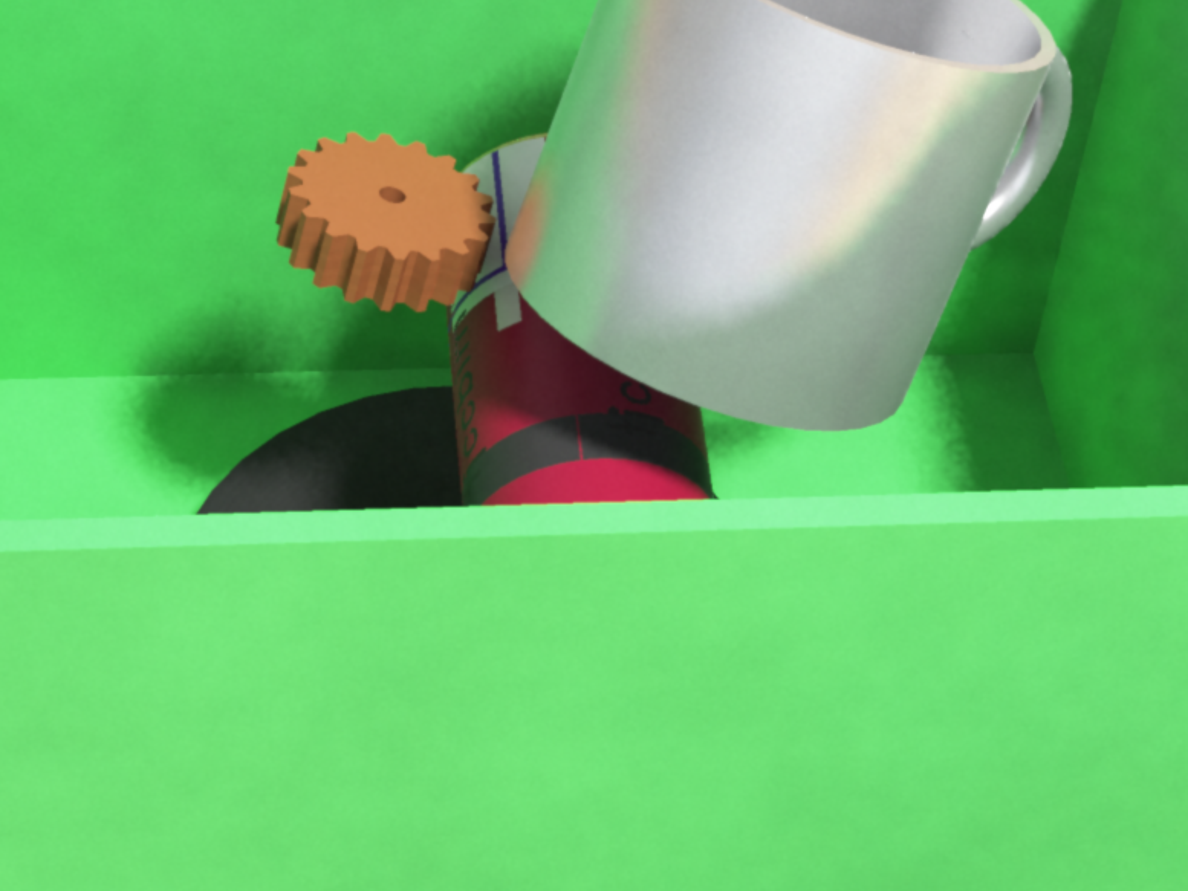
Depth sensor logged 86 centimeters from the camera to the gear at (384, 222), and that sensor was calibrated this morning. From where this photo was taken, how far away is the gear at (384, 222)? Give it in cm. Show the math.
Distance ≈ 86.0 cm (your figure)
There's nothing to calculate: the depth is 86.0 cm.
